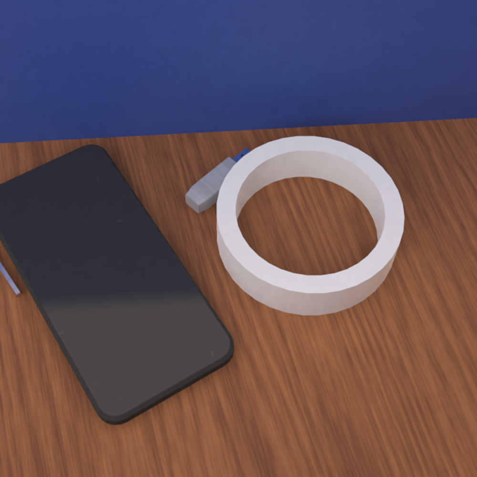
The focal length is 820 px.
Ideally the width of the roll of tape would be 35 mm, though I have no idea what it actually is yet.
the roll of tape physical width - 93 mm.
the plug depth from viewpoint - 442 mm.
